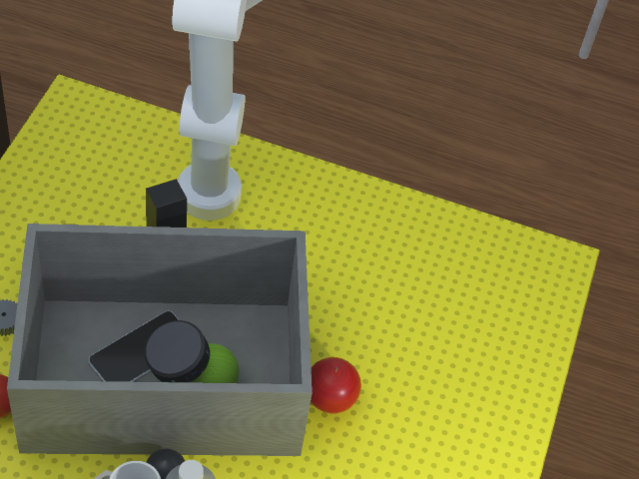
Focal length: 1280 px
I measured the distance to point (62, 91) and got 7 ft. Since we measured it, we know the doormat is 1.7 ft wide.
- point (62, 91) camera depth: 7 ft
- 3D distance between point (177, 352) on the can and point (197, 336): 0.1 ft
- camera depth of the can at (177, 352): 5.7 ft
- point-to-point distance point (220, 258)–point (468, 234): 1.4 ft
